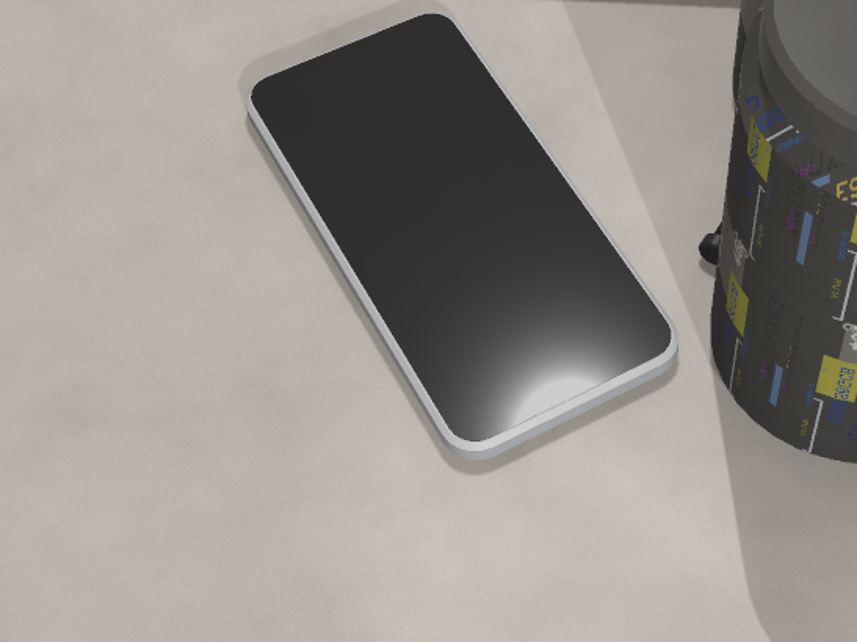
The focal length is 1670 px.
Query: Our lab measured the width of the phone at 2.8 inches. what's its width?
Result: 2.8 inches
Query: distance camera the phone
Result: about 18.6 inches
